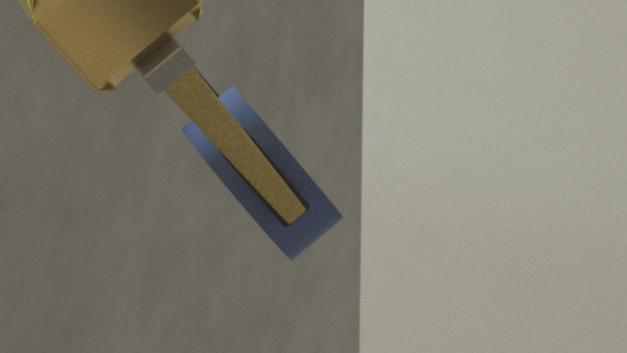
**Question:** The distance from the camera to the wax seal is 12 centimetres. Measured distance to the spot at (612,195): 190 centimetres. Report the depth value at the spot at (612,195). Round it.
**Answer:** 190 centimetres.

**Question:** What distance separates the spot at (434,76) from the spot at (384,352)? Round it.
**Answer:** 43 centimetres.

